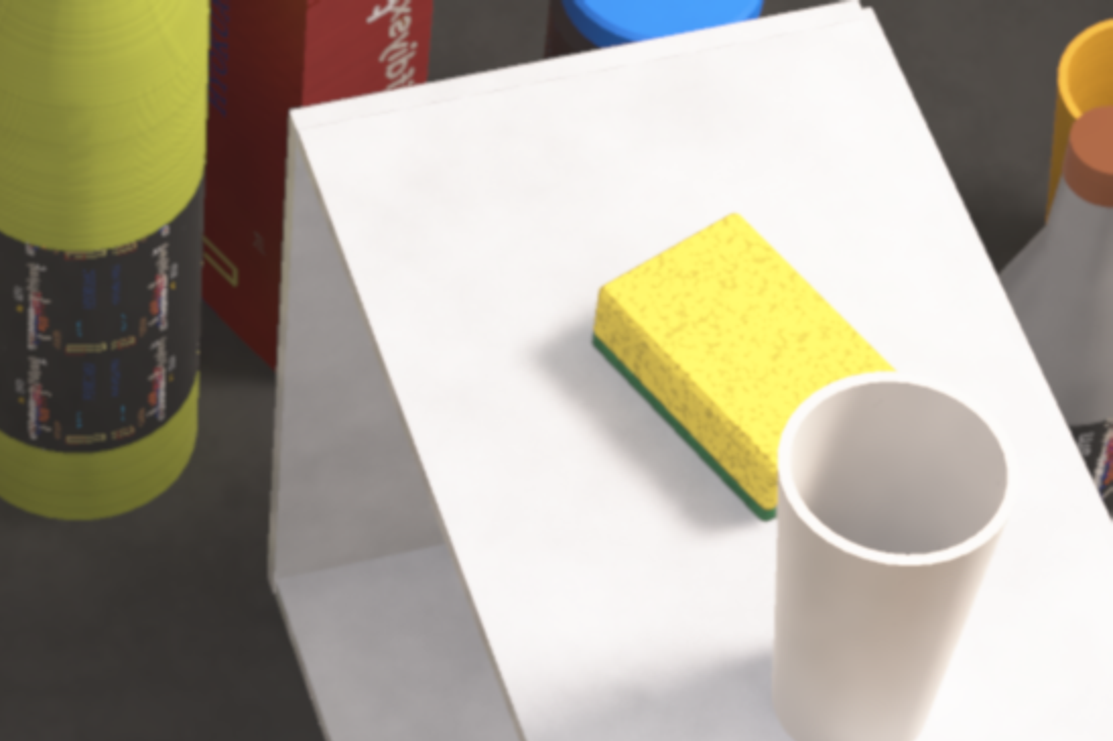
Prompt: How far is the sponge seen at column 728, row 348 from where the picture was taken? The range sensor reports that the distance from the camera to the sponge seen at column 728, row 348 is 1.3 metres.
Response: 1.3 metres

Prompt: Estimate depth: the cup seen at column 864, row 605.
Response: about 1.19 metres

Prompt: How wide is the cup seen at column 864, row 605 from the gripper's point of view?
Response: about 0.05 metres

